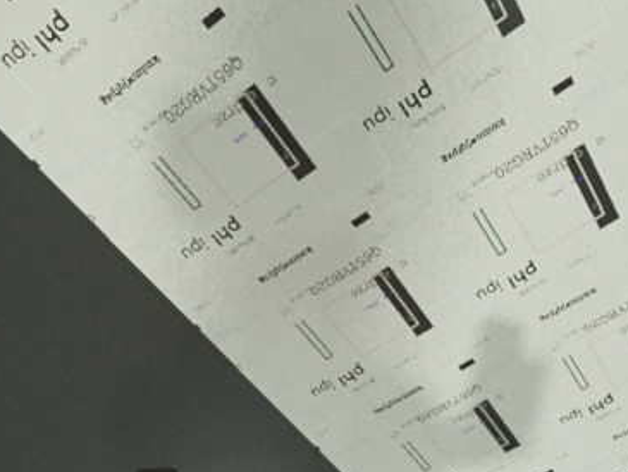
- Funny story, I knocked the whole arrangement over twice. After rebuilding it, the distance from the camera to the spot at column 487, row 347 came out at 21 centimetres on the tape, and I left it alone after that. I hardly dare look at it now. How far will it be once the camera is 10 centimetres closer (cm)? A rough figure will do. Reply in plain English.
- That would be 11 centimetres.
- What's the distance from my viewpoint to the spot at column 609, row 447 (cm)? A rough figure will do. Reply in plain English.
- Seen from the camera, the spot at column 609, row 447 lies at a depth of 23 centimetres.
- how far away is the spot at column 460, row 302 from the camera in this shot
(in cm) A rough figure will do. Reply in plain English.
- The spot at column 460, row 302 has a depth from the camera of 20 centimetres.
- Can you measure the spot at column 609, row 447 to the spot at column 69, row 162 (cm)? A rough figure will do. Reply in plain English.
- The direct distance between the spot at column 609, row 447 and the spot at column 69, row 162 works out to 21 centimetres.
